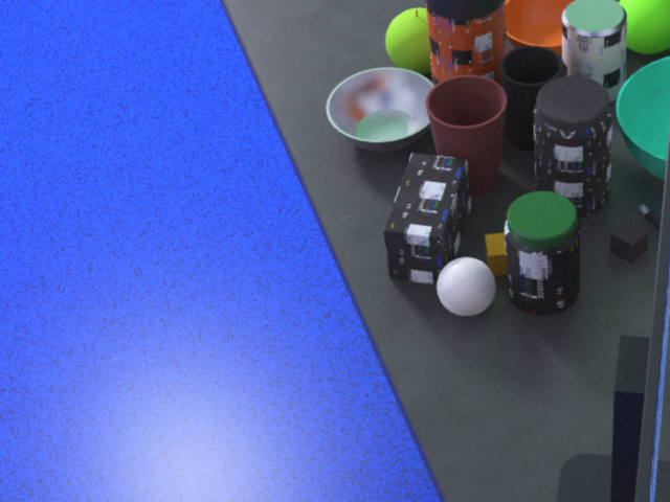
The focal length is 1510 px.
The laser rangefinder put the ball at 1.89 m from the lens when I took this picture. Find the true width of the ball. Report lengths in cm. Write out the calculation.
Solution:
Depth = 189.0 cm, as given
Endpoints: (438, 286), (494, 286)
Apparent span = 494 − 438 = 56 px
Actual span = depth × apparent span ÷ focal length = 189.0 × 56 ÷ 1510 = 7.0 cm
